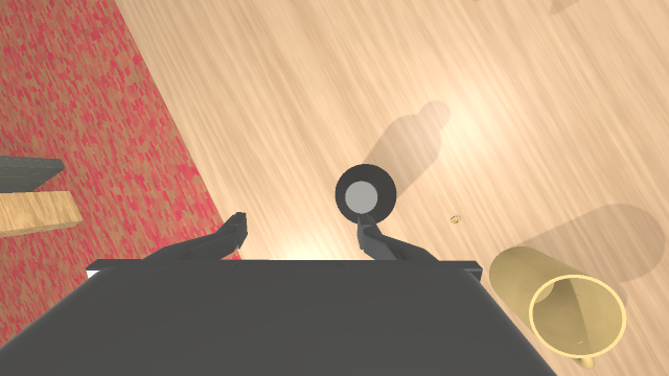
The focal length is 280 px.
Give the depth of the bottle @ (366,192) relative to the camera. Approx. 25.9 centimeters
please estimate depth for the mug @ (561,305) Approx. 32.8 centimeters
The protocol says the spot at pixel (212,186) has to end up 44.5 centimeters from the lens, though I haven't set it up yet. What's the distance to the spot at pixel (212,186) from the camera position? Approx. 44.9 centimeters
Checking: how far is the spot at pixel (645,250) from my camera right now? Approx. 33.8 centimeters
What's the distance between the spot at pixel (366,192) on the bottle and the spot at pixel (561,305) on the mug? Approx. 28.1 centimeters
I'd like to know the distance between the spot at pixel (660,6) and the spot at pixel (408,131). Approx. 31.5 centimeters
